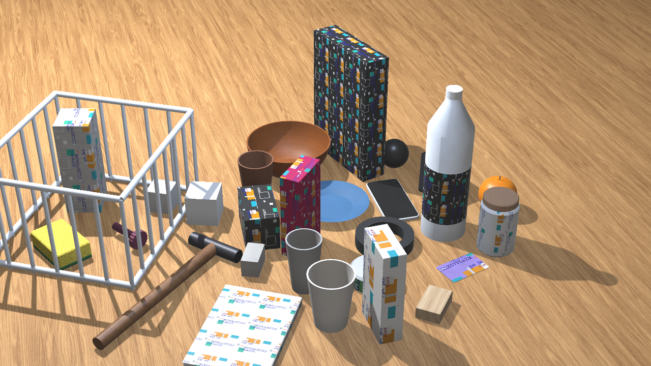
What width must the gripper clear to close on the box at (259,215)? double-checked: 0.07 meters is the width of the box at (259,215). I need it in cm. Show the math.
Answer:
Physical span ≈ 7.0 cm (as stated)
No estimate is needed, so the answer is 7.0 cm.
